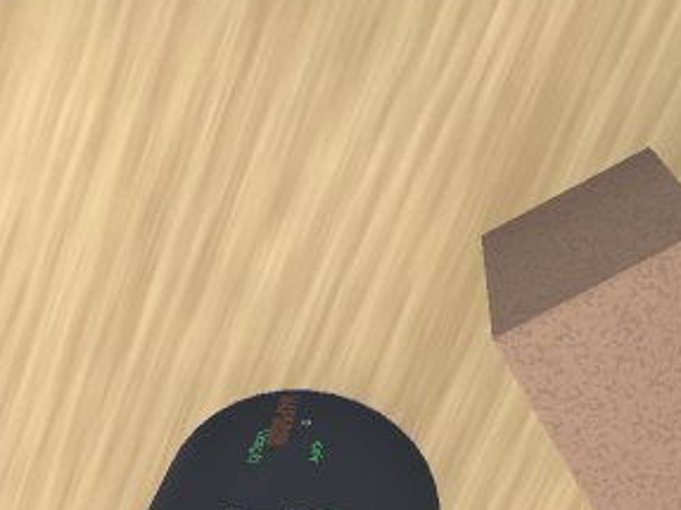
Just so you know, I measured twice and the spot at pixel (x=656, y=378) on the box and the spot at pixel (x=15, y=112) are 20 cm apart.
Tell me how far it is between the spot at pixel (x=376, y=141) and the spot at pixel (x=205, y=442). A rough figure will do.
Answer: The spot at pixel (x=376, y=141) and the spot at pixel (x=205, y=442) are 10 cm apart.
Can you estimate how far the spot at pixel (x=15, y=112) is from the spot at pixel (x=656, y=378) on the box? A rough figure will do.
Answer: The direct distance between the spot at pixel (x=656, y=378) on the box and the spot at pixel (x=15, y=112) works out to 20 cm.
